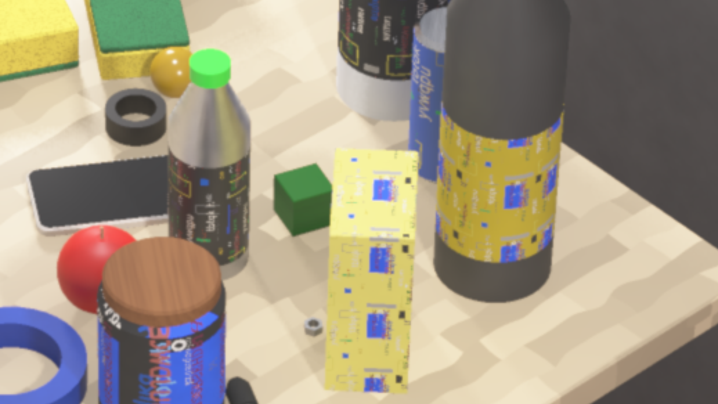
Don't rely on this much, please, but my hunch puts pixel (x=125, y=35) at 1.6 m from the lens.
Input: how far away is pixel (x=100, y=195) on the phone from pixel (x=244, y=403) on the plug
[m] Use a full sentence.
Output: In the real scene, pixel (x=244, y=403) on the plug and pixel (x=100, y=195) on the phone are separated by 0.26 m, point to point.
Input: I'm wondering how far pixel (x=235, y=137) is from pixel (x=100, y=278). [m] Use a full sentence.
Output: From pixel (x=100, y=278) to pixel (x=235, y=137) it is 0.14 m.
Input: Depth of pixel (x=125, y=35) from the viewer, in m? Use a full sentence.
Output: Seen from the camera, pixel (x=125, y=35) lies at a depth of 3.47 m.
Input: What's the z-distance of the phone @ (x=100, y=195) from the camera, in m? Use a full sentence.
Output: Measured from the camera, the phone @ (x=100, y=195) is 3.36 m away.
